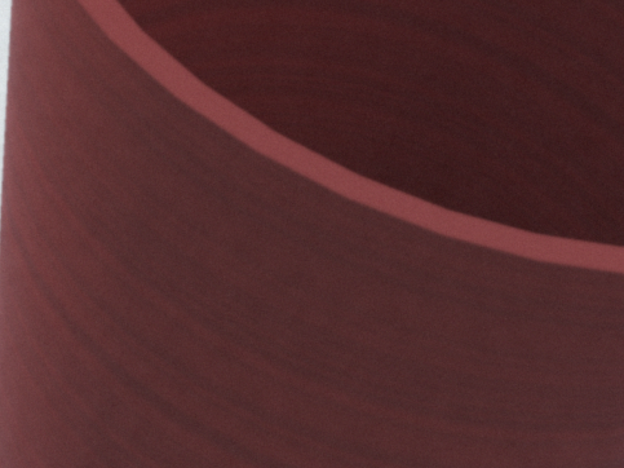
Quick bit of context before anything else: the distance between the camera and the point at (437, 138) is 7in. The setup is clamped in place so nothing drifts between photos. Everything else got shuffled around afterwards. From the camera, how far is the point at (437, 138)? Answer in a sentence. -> No need to estimate: it's 7in.
